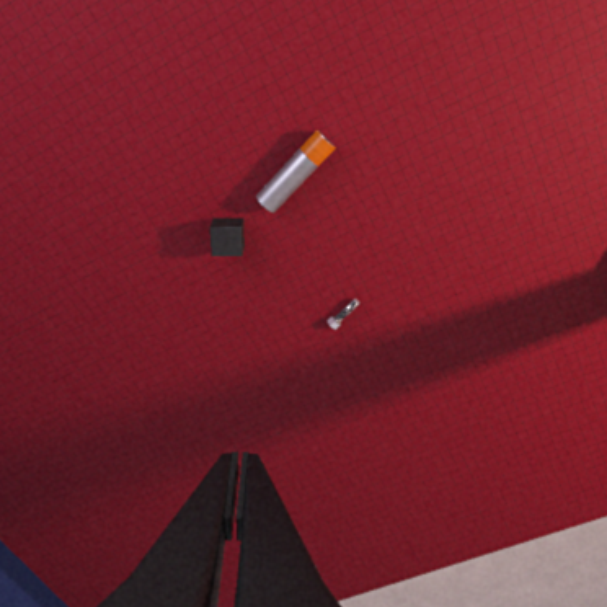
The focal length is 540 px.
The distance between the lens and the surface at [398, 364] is 47.5 cm.
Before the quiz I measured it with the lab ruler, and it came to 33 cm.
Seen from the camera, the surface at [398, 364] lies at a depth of 33 cm.
